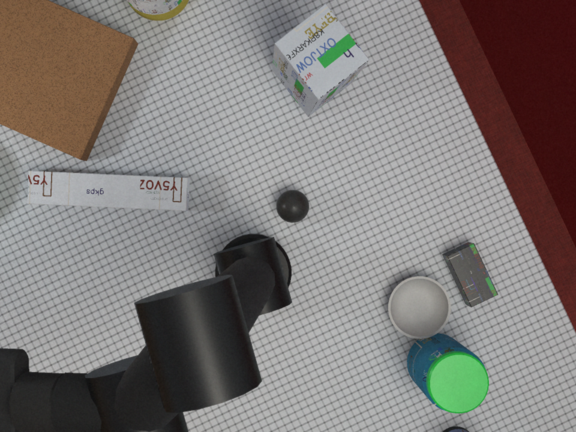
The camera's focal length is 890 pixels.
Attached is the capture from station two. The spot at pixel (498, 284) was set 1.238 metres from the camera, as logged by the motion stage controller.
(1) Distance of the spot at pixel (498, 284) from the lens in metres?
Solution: 1.238
